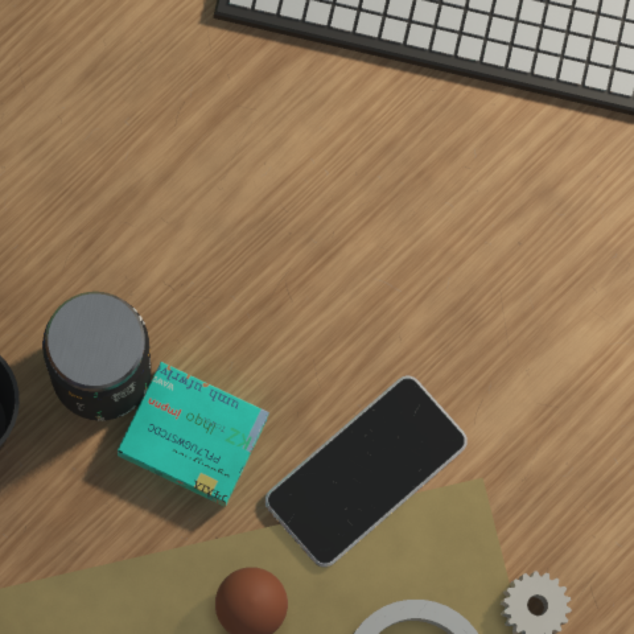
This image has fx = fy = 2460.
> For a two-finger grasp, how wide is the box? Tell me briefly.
Probably around 0.08 meters.
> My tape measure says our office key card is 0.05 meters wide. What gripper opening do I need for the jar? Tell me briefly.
I'd put it at 0.07 meters.
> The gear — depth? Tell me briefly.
I'd say 1.72 meters.
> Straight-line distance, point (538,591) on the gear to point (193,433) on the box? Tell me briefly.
About 0.26 meters.
